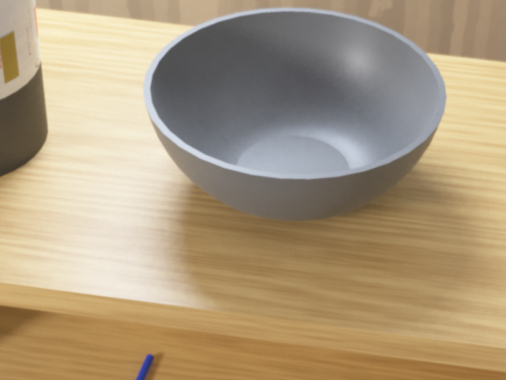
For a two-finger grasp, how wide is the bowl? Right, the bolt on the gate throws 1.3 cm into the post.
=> Just about 12.3 cm.
